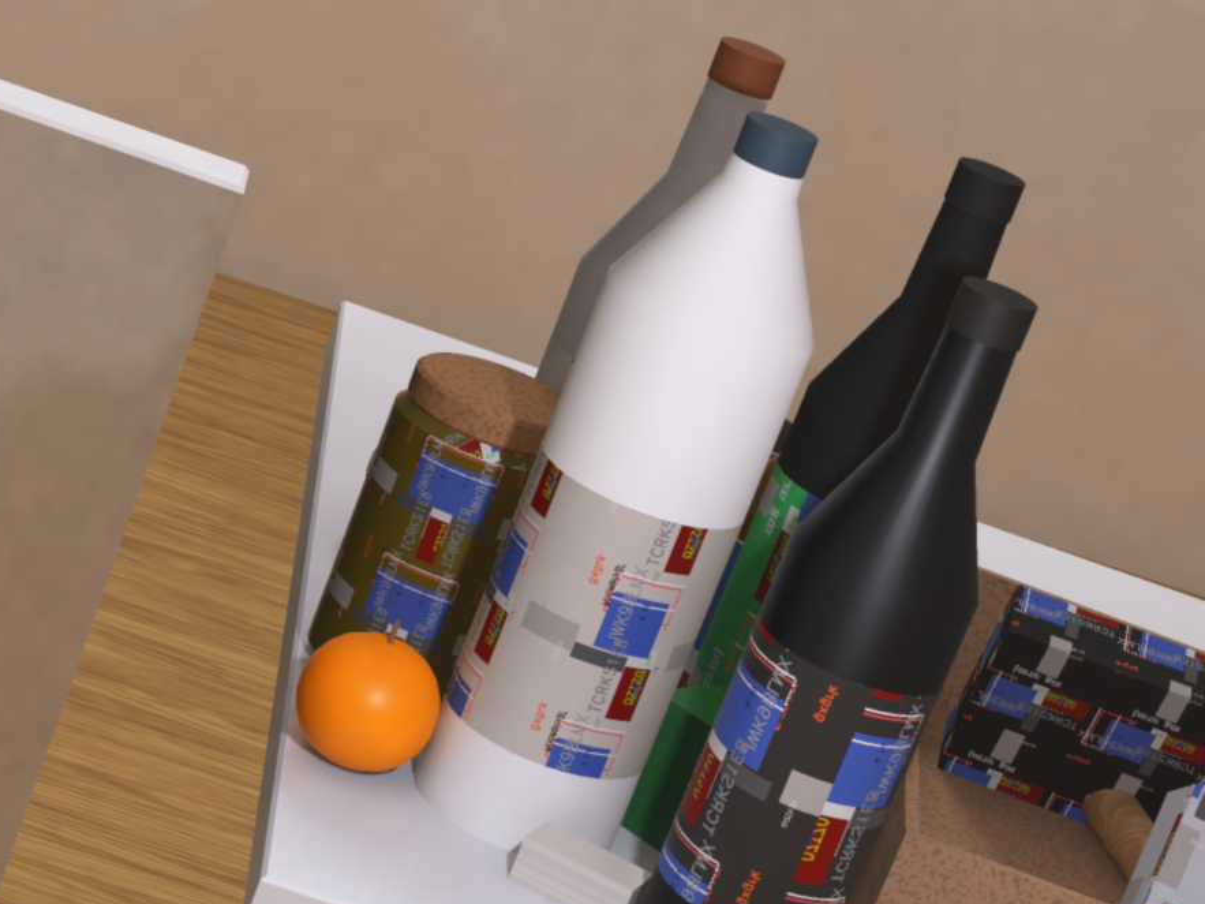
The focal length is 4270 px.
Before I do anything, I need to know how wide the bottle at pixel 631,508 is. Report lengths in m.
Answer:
Around 0.09 metres, I'd say.
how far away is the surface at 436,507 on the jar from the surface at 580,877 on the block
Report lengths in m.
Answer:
It's about 0.19 metres.
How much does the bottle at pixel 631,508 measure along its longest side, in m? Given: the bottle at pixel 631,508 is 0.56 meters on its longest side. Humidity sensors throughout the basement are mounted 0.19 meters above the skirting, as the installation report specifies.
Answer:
You said it's 0.56 metres.
